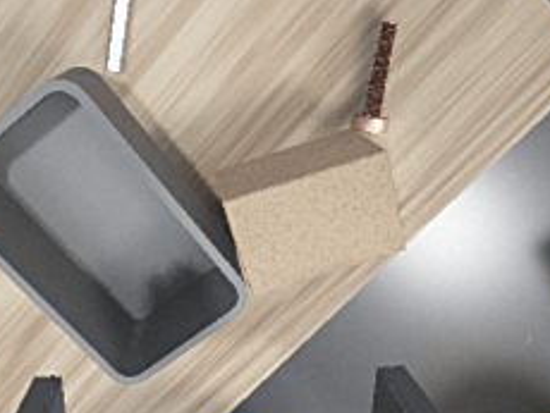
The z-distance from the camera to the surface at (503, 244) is 297 mm.
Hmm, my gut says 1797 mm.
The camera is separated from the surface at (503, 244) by 297 mm.
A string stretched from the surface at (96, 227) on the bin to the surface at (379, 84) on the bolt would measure 134 mm.
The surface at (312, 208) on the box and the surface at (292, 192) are 10 mm apart.
